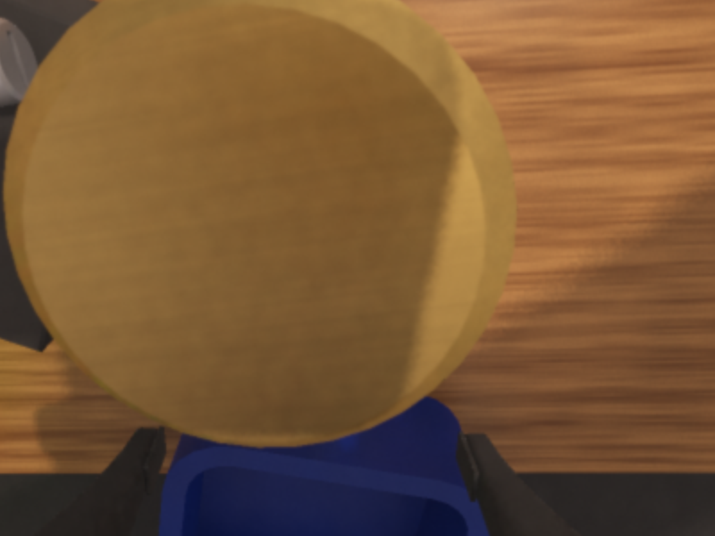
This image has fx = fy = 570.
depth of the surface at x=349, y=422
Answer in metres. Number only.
0.063
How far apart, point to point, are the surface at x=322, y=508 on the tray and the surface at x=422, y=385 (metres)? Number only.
0.199
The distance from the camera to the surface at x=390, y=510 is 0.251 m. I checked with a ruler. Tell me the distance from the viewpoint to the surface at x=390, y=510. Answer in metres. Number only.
0.251
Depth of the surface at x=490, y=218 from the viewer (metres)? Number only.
0.058
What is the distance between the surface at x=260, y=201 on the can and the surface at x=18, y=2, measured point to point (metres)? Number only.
0.094
